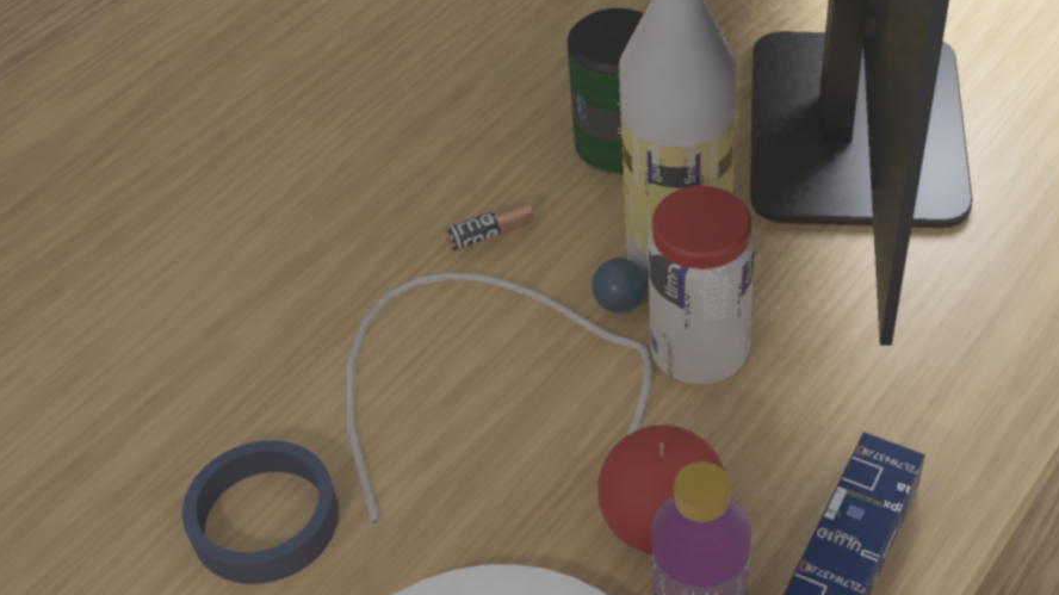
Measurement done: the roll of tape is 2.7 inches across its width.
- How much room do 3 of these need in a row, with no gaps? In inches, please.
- 8.1 inches
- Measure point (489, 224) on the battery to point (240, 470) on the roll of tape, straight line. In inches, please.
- 7.7 inches
